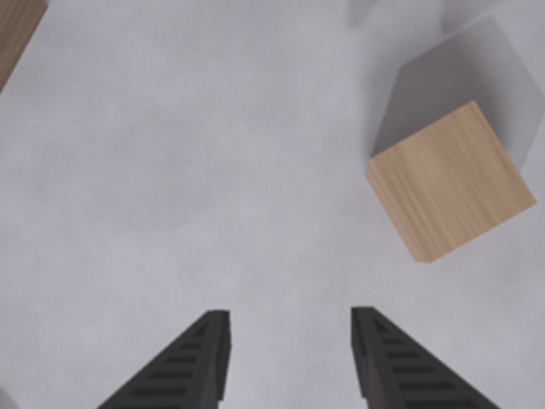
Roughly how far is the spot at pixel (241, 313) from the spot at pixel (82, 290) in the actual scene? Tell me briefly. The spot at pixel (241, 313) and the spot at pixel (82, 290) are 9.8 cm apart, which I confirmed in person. 9.8 cm, as you mentioned.
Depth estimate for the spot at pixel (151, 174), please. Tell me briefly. It's 37.9 cm away.
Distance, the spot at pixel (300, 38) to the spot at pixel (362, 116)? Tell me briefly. It comes to 6.1 cm.
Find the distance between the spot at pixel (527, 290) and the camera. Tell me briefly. It's 35 cm away.
